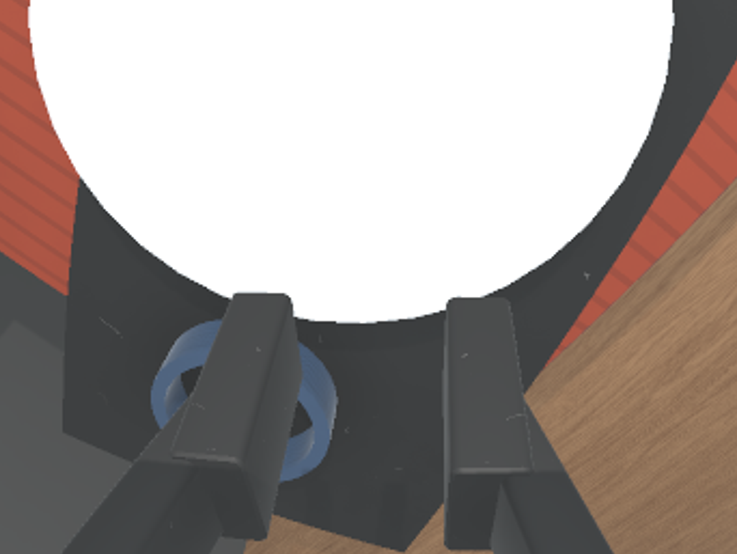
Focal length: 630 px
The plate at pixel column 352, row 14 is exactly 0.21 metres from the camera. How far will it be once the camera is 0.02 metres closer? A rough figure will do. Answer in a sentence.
Going by the figure you gave, it's 0.19 metres.
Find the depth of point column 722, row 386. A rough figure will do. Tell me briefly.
1.22 metres.
